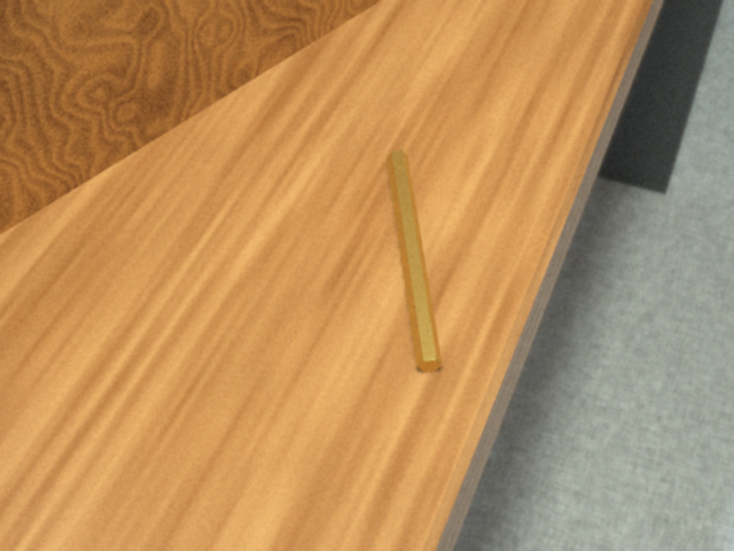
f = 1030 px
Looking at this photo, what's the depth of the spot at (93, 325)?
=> The range from the camera to the spot at (93, 325) is 220 millimeters.
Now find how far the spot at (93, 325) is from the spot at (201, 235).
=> Between the spot at (201, 235) and the spot at (93, 325), the distance is 33 millimeters.
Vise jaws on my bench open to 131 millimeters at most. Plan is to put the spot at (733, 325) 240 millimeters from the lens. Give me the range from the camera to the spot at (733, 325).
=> The distance from the camera to the spot at (733, 325) is 1099 millimeters.
